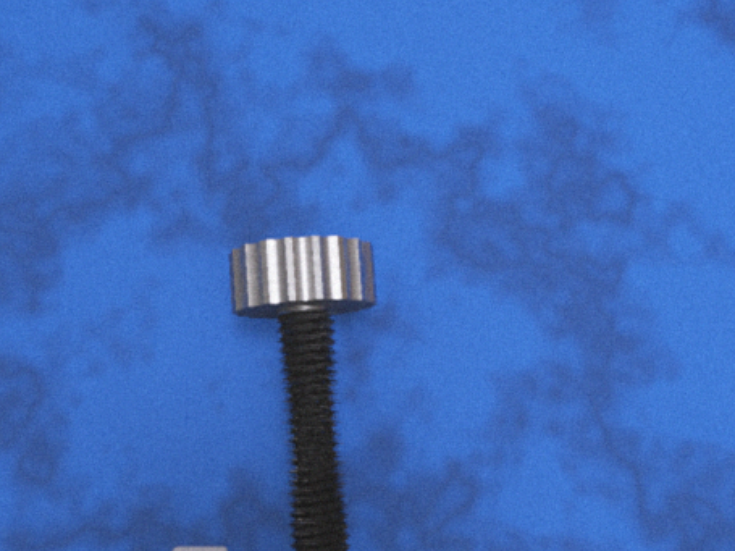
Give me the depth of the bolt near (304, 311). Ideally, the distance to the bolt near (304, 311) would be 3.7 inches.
4.9 inches
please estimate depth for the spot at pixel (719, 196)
5.6 inches
